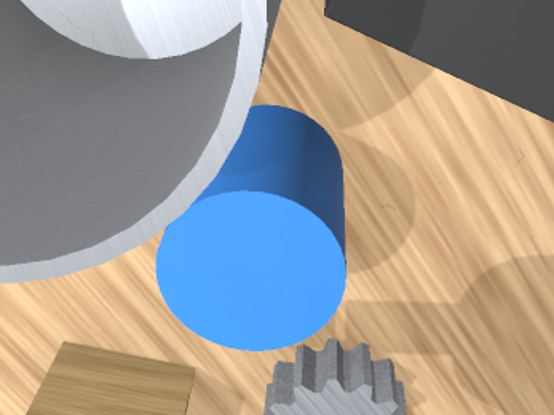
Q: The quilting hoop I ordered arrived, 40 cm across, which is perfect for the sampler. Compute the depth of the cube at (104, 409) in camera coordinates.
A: Around 22.2 cm
